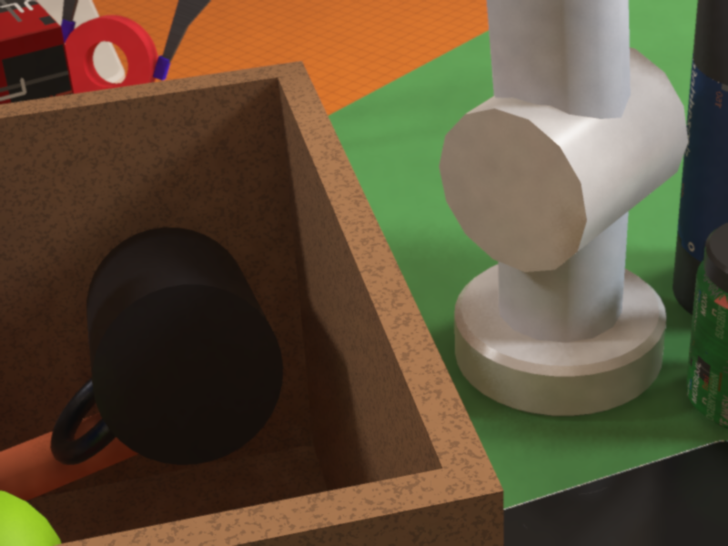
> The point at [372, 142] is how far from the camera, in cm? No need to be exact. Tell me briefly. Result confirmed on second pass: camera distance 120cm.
Based on your figure, 120cm.
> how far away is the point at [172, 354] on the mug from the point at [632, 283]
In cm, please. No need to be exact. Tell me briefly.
40cm
